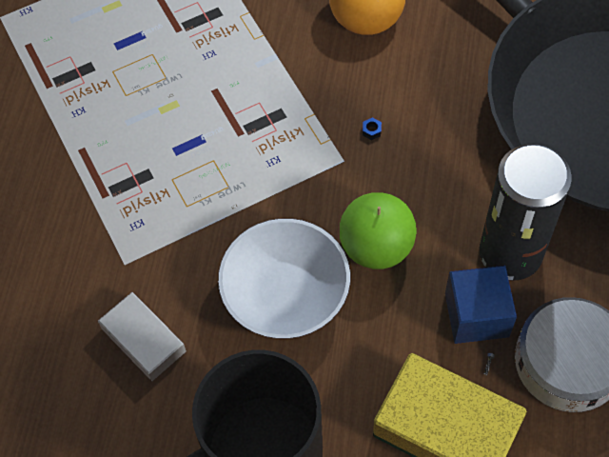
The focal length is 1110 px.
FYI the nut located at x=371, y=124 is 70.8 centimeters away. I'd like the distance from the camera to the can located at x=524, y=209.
58 centimeters.
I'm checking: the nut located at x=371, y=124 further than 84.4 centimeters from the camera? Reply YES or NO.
NO.
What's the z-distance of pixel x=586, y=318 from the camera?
61.9 centimeters.
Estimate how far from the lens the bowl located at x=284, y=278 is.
66 centimeters.
